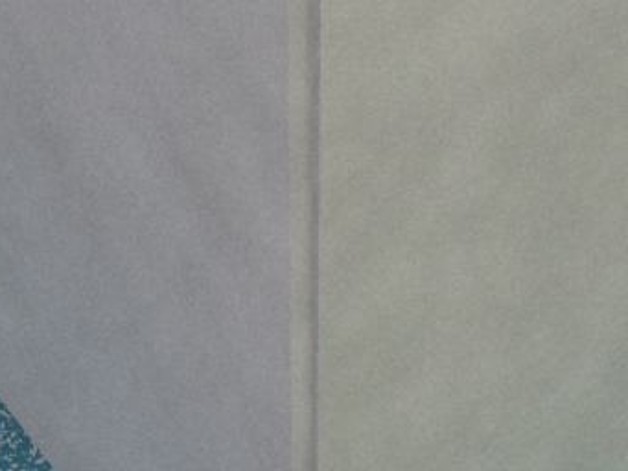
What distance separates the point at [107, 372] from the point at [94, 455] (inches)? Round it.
~3 inches

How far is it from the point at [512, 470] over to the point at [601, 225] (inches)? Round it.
roughly 5 inches

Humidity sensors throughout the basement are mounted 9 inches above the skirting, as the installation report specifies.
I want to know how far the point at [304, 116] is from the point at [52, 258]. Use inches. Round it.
~10 inches

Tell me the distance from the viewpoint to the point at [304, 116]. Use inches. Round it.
27 inches.

